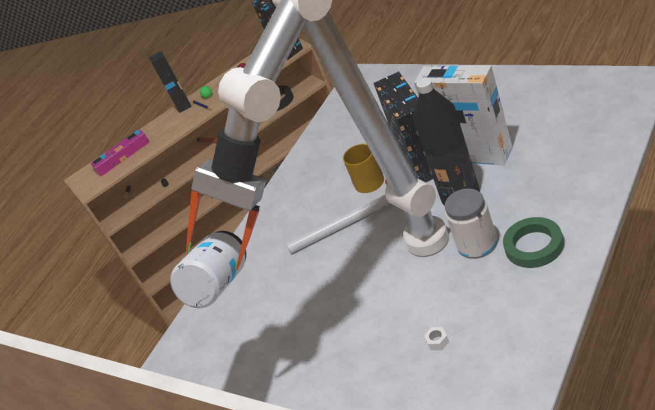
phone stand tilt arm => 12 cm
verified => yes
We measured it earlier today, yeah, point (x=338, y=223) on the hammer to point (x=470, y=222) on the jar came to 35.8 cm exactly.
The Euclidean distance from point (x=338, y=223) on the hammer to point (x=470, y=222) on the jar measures 35.8 cm.
